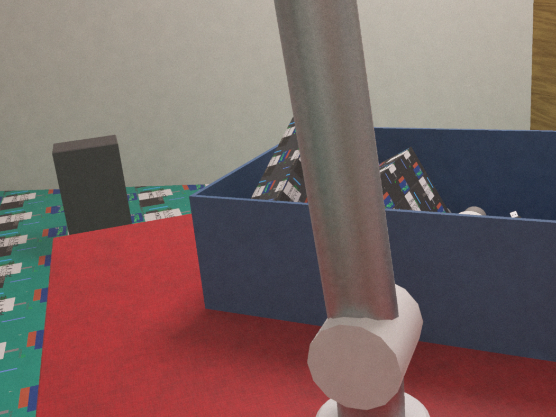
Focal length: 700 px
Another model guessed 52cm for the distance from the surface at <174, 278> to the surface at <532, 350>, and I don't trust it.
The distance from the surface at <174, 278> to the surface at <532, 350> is 55.6cm.
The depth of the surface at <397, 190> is 96.5cm.
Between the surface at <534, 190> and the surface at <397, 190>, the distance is 30cm.
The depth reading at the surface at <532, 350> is 80cm.
